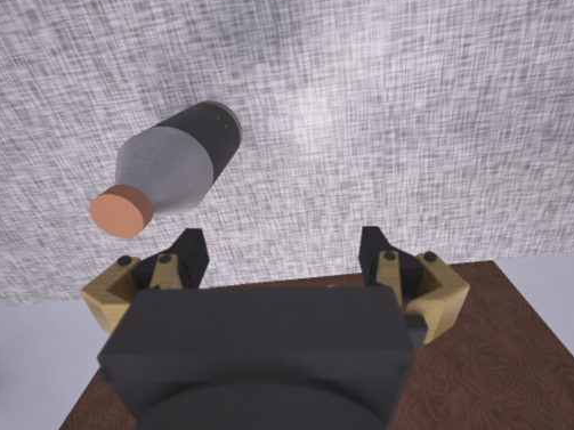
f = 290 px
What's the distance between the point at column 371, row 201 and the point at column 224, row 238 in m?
approx. 0.214 metres

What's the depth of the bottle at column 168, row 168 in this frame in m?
approx. 0.202 metres

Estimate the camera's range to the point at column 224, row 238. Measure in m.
approx. 0.423 metres

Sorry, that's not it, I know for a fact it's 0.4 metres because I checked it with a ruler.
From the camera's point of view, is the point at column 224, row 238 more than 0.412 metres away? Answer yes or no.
no

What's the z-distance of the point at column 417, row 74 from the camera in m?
approx. 0.28 metres

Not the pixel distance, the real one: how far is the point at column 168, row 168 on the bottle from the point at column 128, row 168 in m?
approx. 0.022 metres

